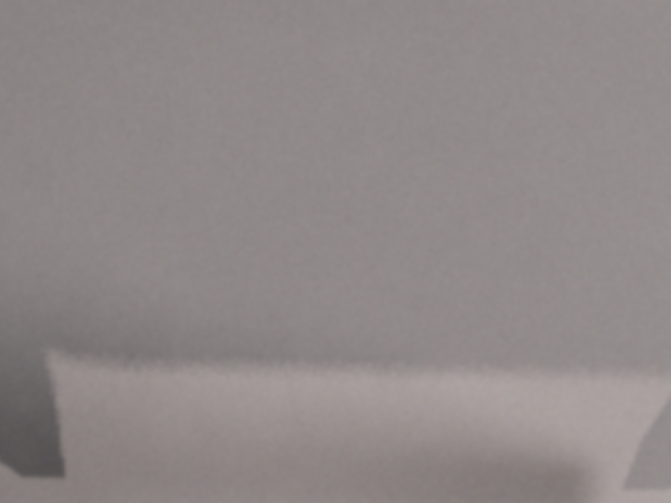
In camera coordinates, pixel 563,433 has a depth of 11.8 cm.
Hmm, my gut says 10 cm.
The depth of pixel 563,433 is 11.8 cm.
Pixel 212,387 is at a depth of 11.4 cm.
